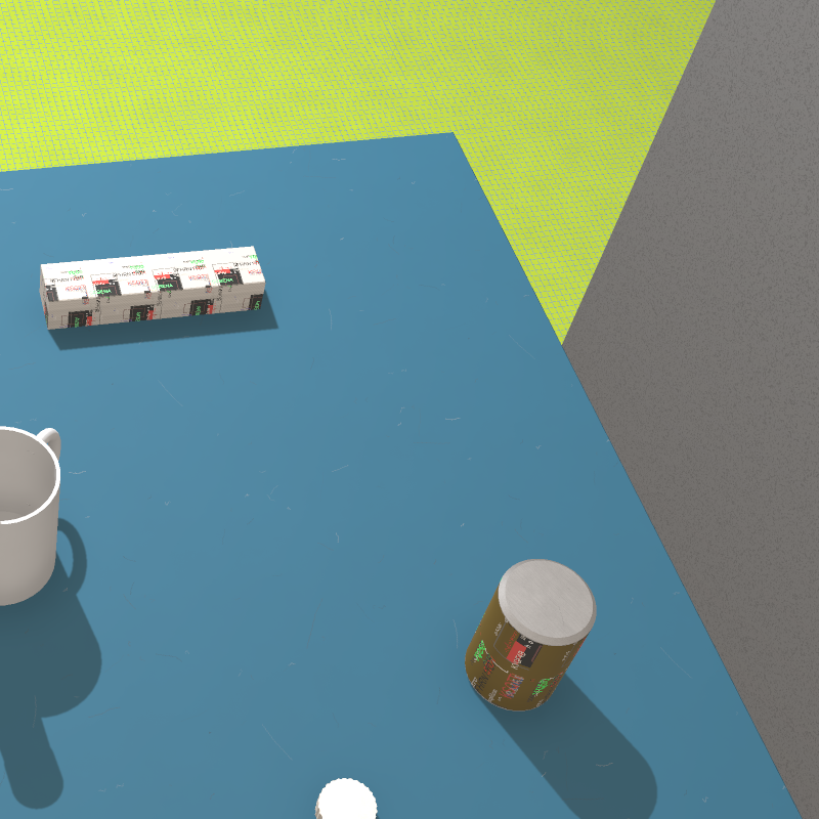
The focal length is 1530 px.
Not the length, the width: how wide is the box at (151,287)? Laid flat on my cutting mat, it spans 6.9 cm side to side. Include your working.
Real span ≈ 6.9 cm (given)
No estimate is needed, so the answer is 6.9 cm.
